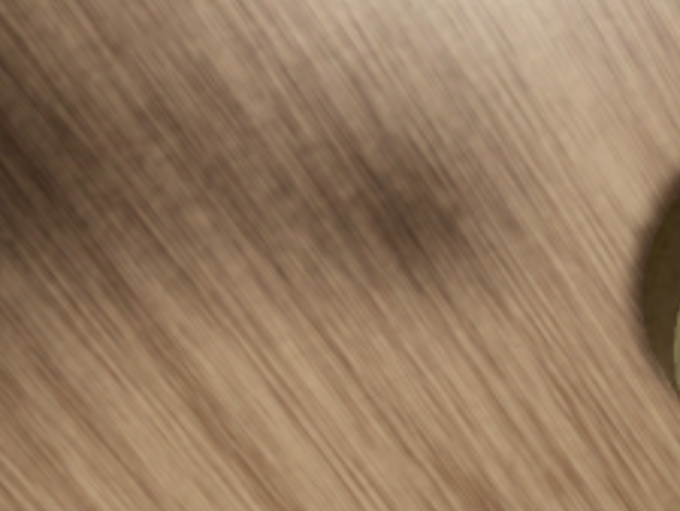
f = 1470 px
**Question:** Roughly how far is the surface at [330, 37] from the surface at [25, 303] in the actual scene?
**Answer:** about 6.9 centimeters

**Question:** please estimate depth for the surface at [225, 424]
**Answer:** about 26.2 centimeters

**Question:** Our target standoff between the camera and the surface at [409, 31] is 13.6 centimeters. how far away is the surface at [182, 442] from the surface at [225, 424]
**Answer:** about 0.8 centimeters

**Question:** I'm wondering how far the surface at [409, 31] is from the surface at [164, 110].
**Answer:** about 4.2 centimeters

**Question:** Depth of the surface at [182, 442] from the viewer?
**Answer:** about 26.3 centimeters

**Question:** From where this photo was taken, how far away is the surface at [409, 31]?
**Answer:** about 23.5 centimeters

